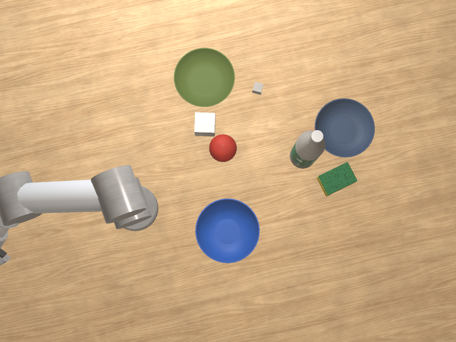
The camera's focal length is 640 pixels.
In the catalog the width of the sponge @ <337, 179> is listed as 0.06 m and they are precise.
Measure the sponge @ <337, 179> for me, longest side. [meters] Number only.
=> 0.1
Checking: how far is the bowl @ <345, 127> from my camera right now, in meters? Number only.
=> 1.86
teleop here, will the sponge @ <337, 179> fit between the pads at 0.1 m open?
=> Yep
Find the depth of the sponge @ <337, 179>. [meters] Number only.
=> 1.81
